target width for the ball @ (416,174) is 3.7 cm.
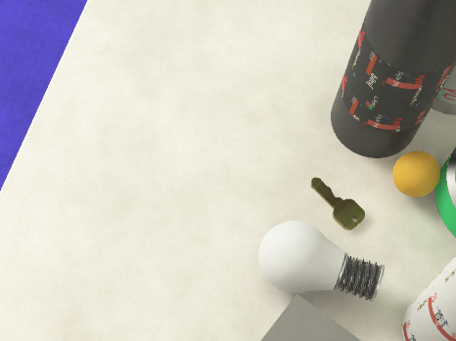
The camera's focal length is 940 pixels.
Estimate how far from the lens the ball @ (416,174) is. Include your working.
True size ≈ 2.9 cm
Edge pixels: (395, 163), (436, 184)
Size in the image = √((436 − 395)² + (184 − 163)²) = 46 px
Depth = focal length × true size / size in the image = 940 × 2.9 / 46 = 59.3 cm
